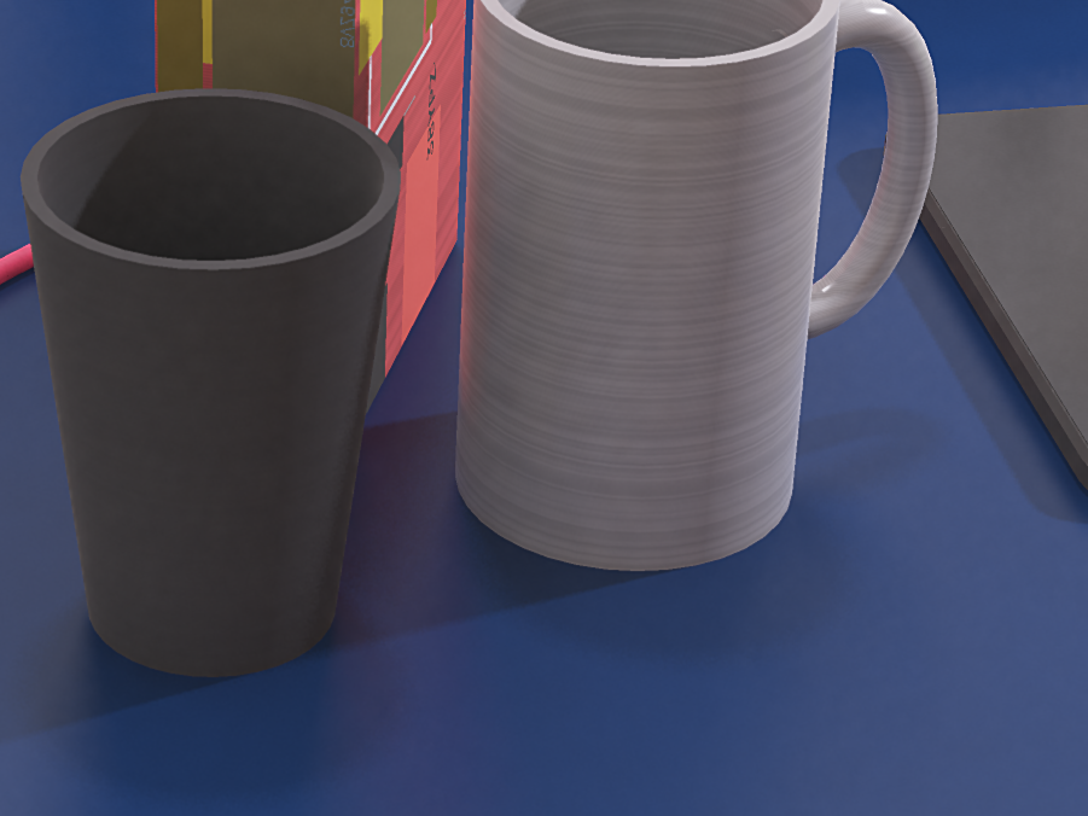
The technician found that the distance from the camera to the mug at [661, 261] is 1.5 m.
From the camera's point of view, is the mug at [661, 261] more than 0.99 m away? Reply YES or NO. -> YES
